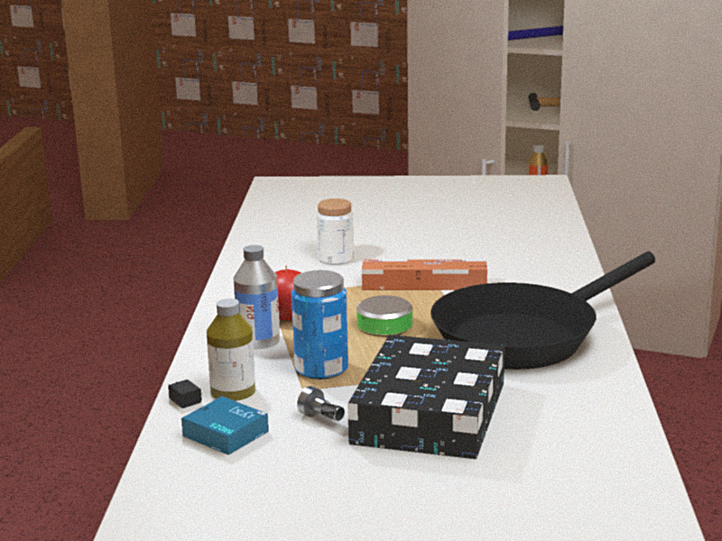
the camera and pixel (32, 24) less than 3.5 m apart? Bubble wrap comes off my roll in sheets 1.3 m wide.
No.
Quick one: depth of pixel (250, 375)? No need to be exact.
The camera sees pixel (250, 375) at a depth of 1.6 m.
